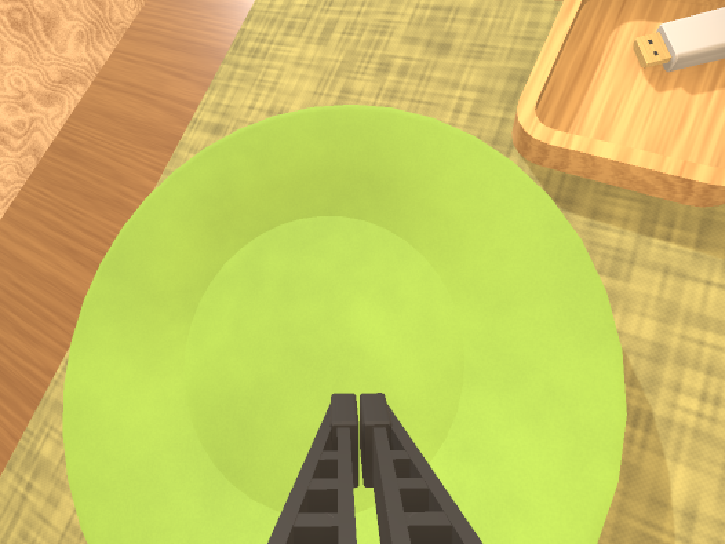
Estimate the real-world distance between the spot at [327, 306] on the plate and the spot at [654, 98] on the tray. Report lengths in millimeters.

162 mm

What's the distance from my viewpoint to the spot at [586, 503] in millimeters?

128 mm

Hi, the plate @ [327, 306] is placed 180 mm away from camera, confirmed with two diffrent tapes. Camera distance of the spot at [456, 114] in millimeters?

197 mm

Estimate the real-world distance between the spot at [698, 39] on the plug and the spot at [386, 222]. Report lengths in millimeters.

142 mm

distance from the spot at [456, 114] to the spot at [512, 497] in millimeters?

159 mm

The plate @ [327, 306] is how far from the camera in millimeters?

180 mm

